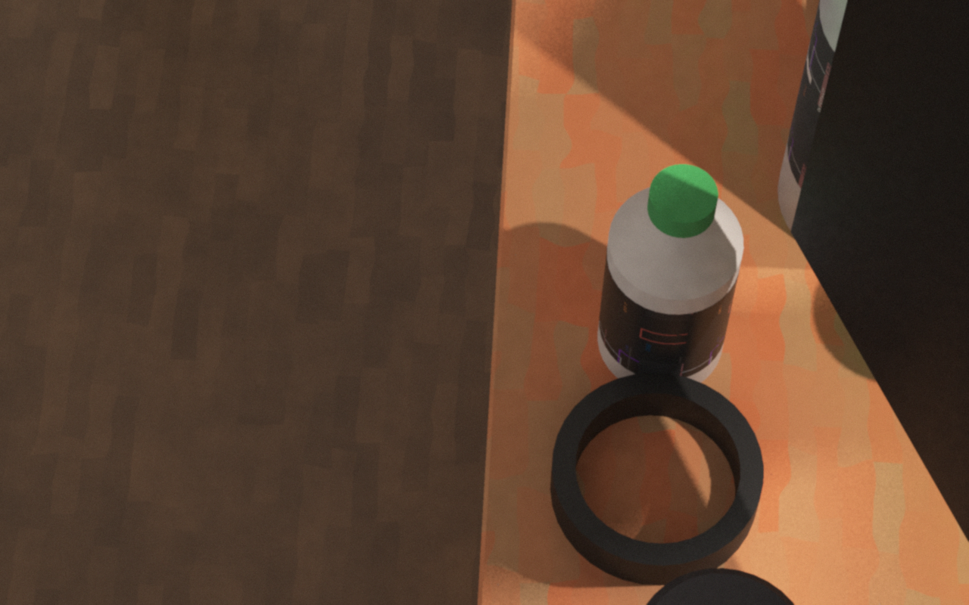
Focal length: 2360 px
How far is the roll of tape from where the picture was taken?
Depth: 1113 mm.
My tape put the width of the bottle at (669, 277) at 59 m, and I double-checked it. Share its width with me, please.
That 59 m doesn't fit this picture. I'd estimate 59 mm.
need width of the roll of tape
About 96 mm across.
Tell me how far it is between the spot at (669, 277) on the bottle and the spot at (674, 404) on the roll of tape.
roughly 91 mm
